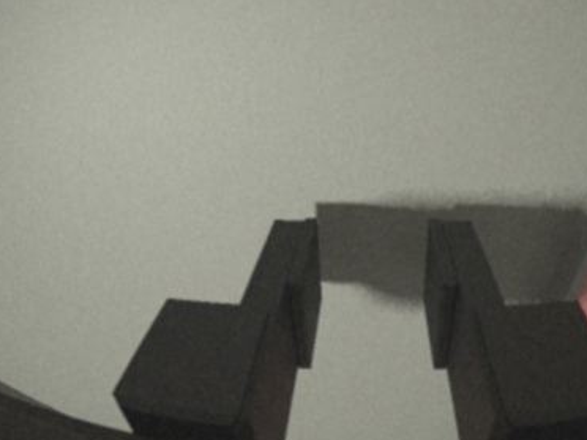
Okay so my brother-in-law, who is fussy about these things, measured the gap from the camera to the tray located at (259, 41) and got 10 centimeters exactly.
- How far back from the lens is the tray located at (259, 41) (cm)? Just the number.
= 10
